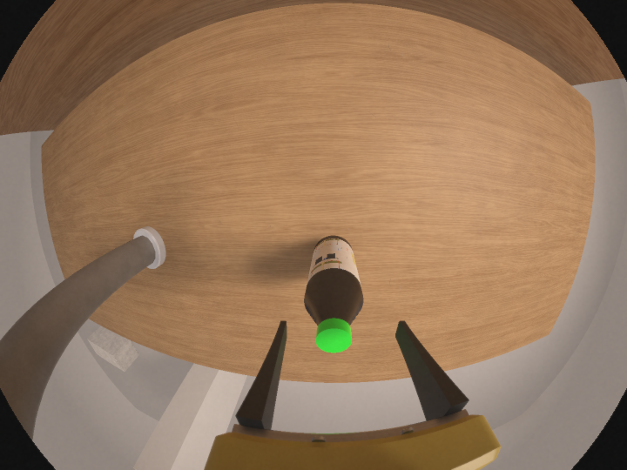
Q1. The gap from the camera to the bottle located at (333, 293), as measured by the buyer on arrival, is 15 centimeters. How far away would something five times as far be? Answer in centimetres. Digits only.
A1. 75

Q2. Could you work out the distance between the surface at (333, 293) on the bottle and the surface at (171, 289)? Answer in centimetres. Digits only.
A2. 30.8

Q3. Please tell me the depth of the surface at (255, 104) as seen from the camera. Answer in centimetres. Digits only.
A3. 21.6

